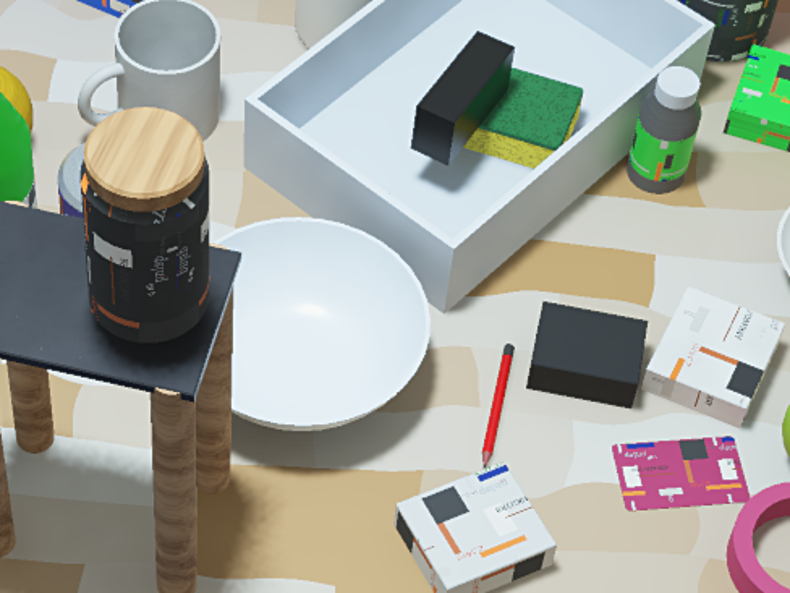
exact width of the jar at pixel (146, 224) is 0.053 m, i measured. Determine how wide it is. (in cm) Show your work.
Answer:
Actual size = 5.3 cm (as stated)
No estimate is needed, so the answer is 5.3 cm.
